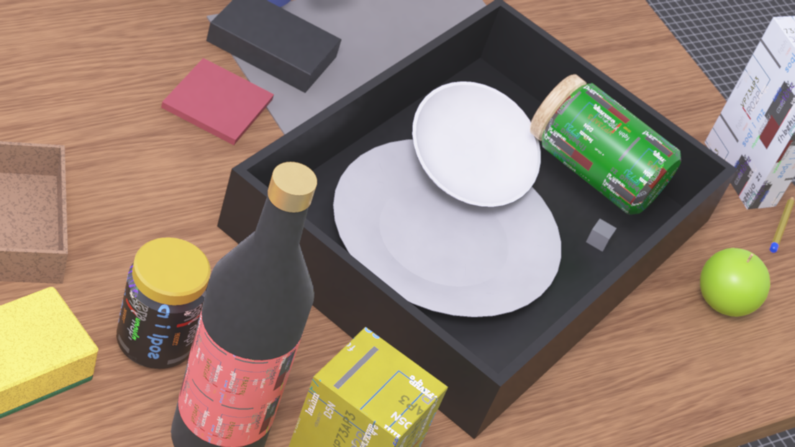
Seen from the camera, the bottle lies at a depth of 112.5 cm.
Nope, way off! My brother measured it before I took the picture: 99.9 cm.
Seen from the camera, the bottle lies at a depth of 99.9 cm.
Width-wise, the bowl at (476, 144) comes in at 11.5 cm.
